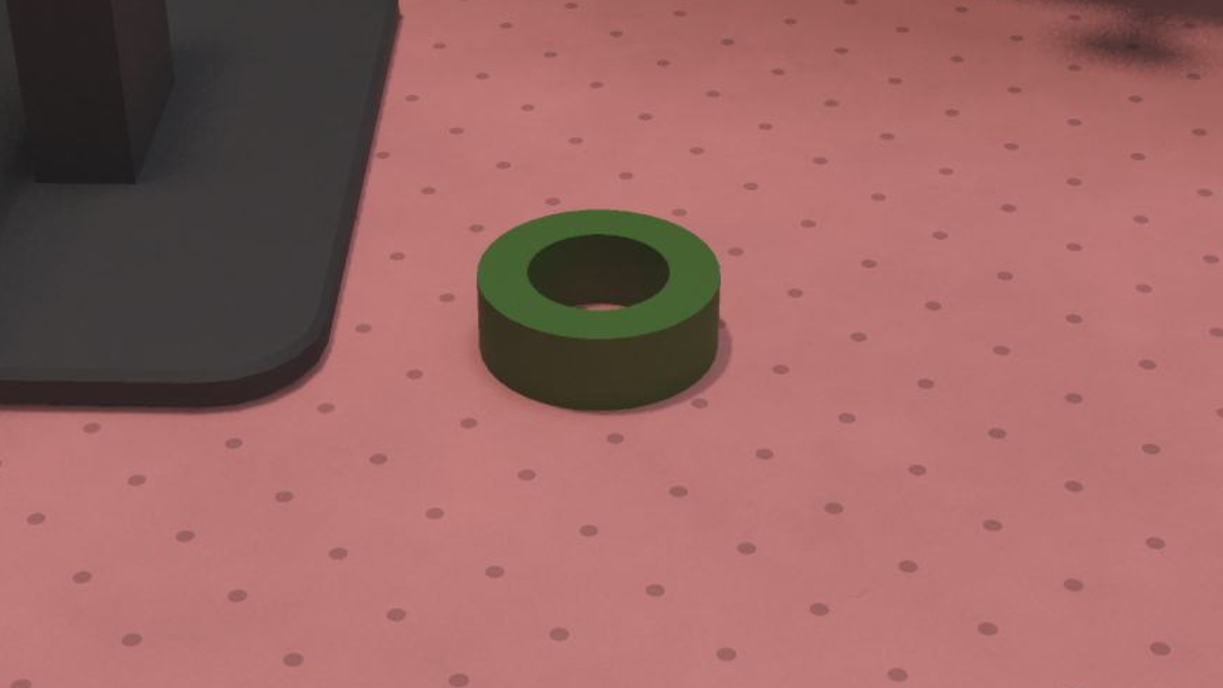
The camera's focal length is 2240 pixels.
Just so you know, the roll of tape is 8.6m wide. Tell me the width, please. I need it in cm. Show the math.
8.6m can't be right, so I'll go by the picture.
Distance ≈ 49.3 cm
Edge pixels: (478, 310), (718, 310)
Span in pixels = 718 - 478 = 240 px
Actual span = distance · span in pixels / focal length = 49.3 · 240 / 2240 = 5.3 cm
